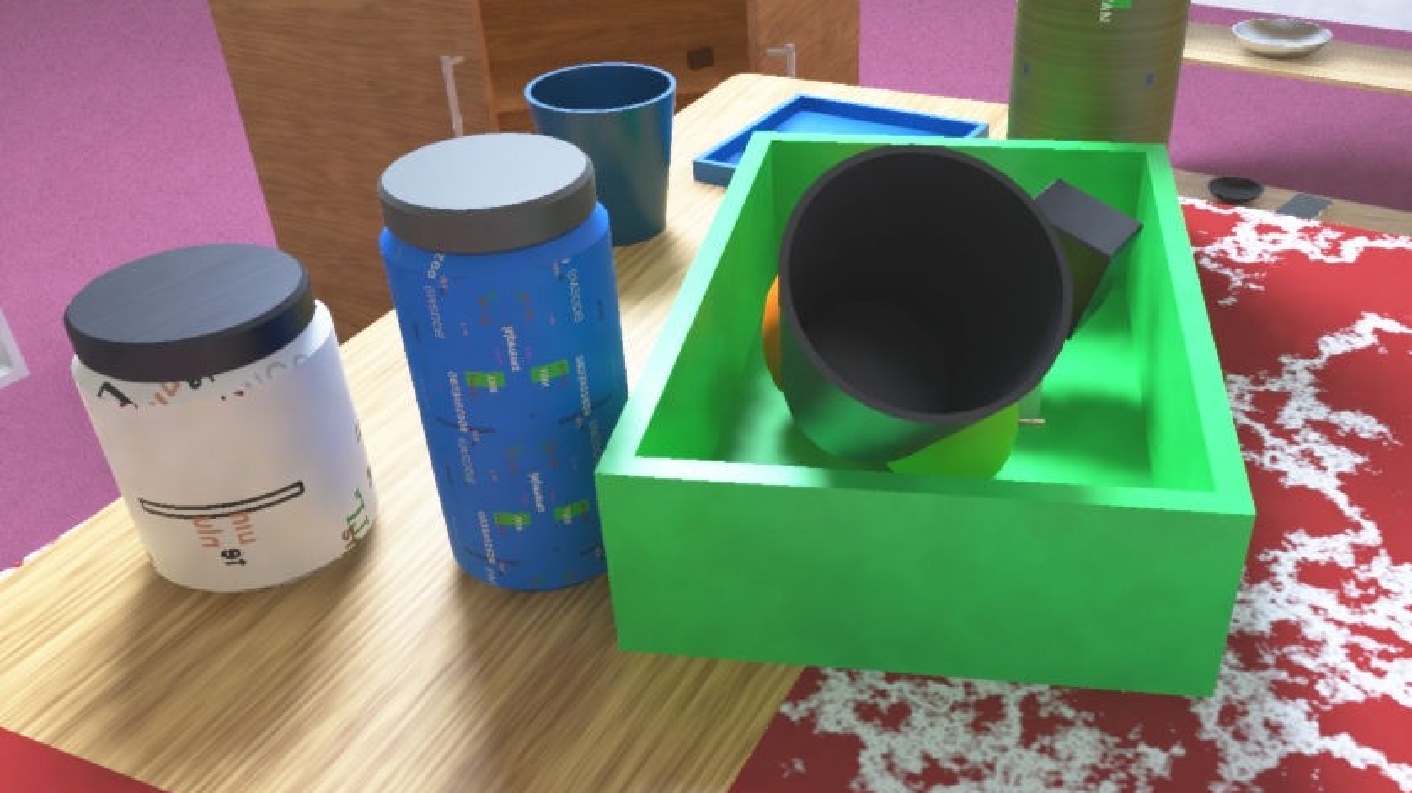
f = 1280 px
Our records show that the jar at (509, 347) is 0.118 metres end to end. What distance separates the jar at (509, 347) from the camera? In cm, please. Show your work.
Actual size ≈ 11.8 cm (your figure)
Opposite edges: (472, 136), (575, 584)
Size in the image = √((575 - 472)² + (584 - 136)²) = 460 px
Depth = focal length · actual size / size in the image = 1280 · 11.8 / 460 = 32.8 cm
